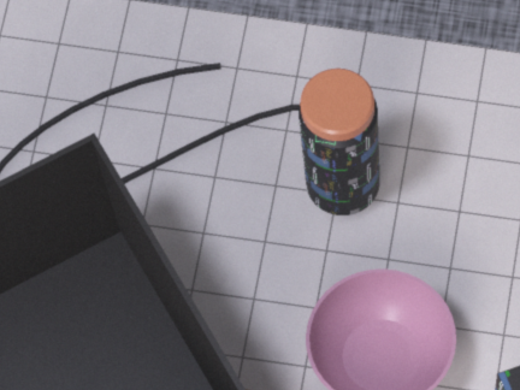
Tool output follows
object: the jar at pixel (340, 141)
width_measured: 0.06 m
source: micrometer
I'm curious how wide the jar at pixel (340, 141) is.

0.06 m

